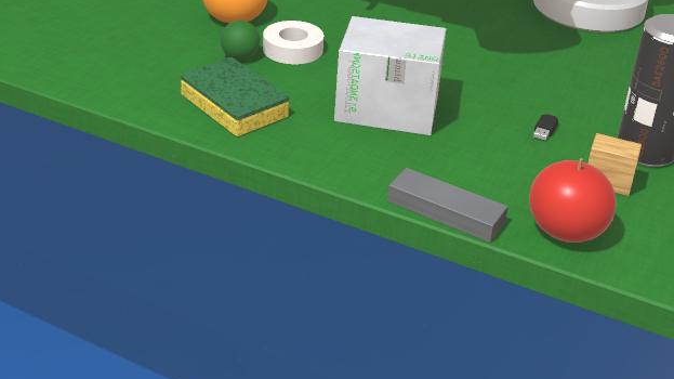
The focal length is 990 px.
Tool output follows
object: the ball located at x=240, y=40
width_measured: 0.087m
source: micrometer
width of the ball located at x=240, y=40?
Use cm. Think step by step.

Physical size: about 8.7 cm, as given
There's nothing to calculate: the width is 8.7 cm.
